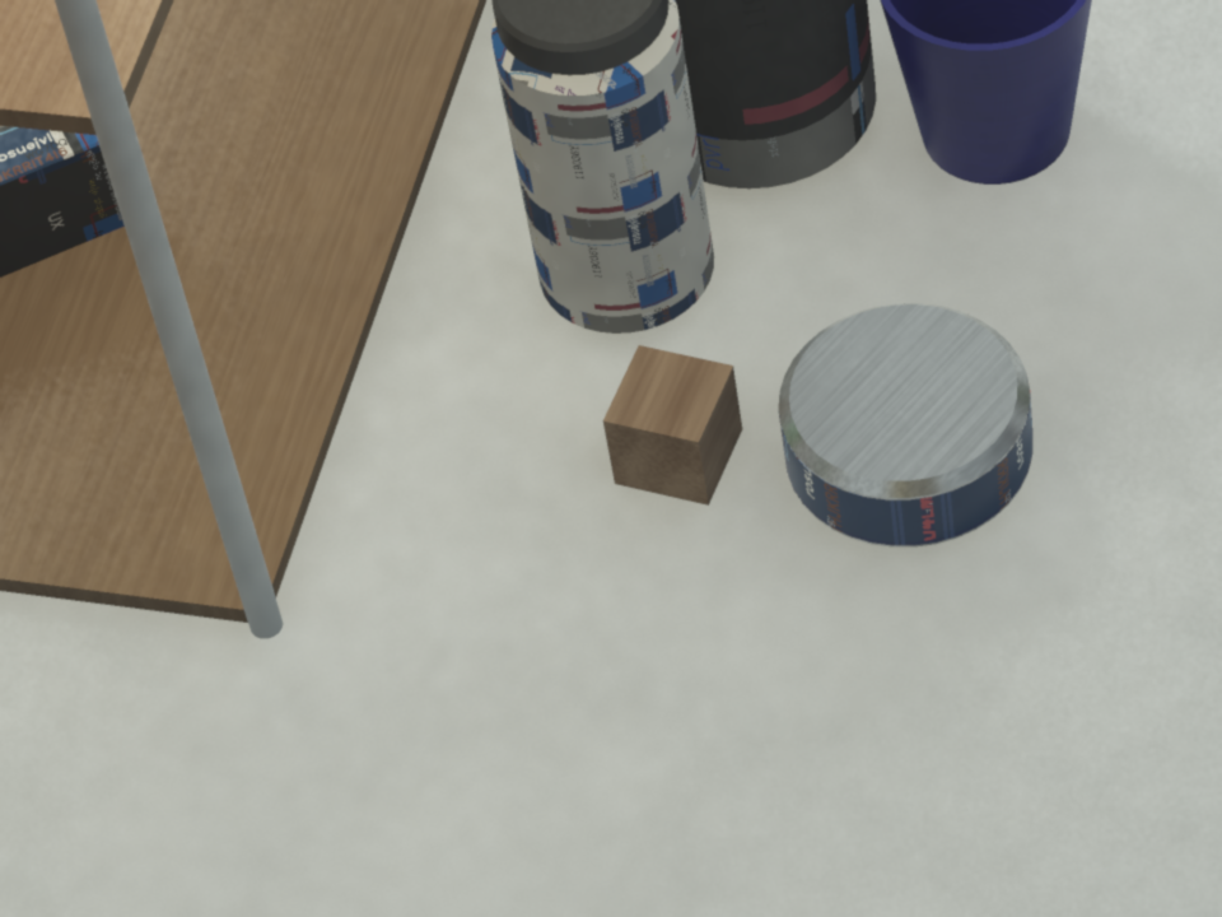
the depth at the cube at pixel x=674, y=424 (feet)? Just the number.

4.6

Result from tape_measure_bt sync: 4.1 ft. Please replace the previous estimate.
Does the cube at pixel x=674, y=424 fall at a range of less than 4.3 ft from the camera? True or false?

True

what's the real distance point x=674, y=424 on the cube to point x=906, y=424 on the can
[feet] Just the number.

0.2

